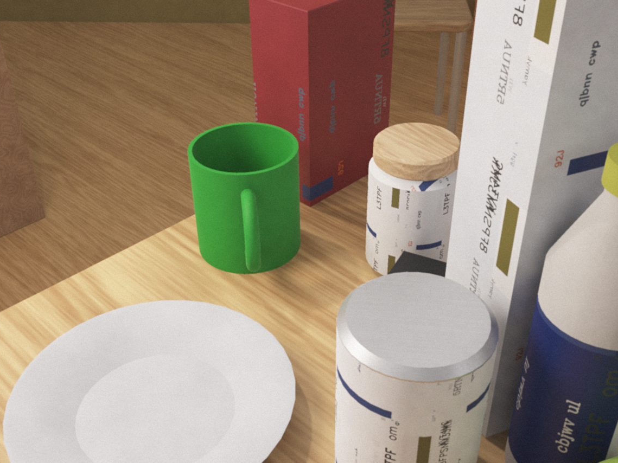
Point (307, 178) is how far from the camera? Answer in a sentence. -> The camera is separated from point (307, 178) by 60.6 cm.
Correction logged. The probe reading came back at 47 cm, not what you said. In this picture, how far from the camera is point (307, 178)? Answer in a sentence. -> Along the camera's viewing axis, point (307, 178) is 47 cm out.
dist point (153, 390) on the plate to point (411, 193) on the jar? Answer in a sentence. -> In the real scene, point (153, 390) on the plate and point (411, 193) on the jar are separated by 15.8 cm, point to point.
